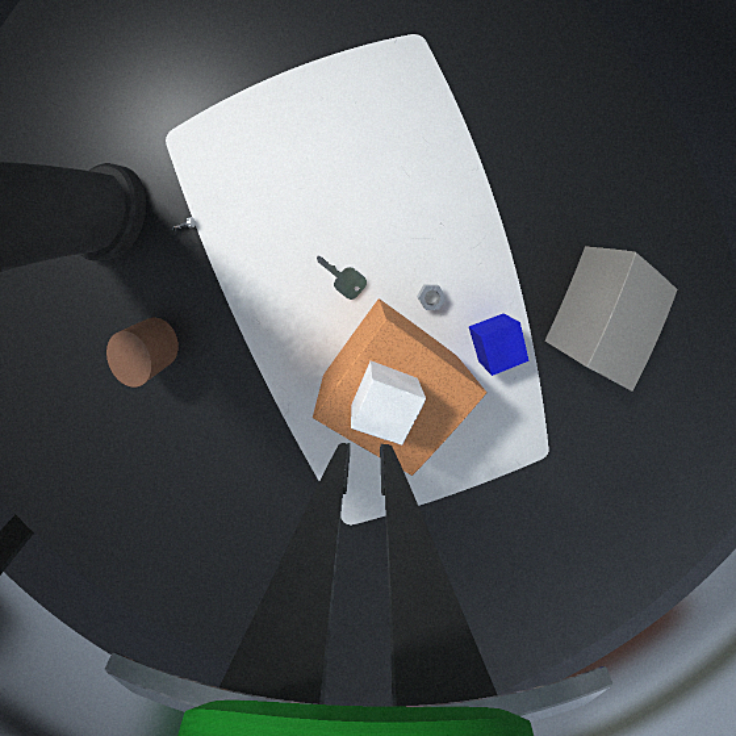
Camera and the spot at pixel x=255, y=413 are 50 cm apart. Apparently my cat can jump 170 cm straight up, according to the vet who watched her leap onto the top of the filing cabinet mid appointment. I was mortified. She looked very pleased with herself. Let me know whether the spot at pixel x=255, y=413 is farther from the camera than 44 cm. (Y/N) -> Y
